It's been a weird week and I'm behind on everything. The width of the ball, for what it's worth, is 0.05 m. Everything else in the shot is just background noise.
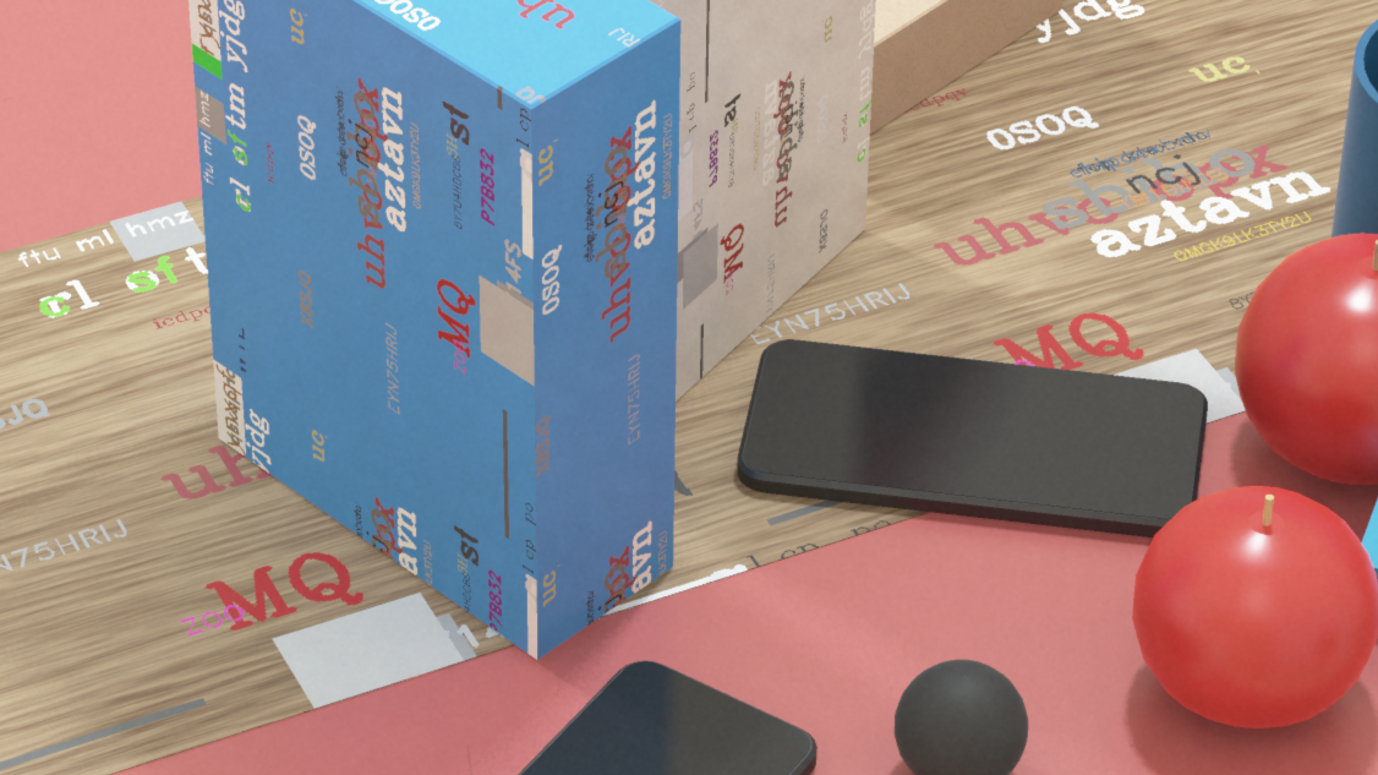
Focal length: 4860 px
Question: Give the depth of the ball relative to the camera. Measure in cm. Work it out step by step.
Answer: Physical size = 5.0 cm (from the question)
Opposite edges: (914, 679), (1007, 773)
Apparent size = √((1007 − 914)² + (773 − 679)²) = 132 px
Depth = focal length × physical size / apparent size = 4860 × 5.0 / 132 = 184.1 cm
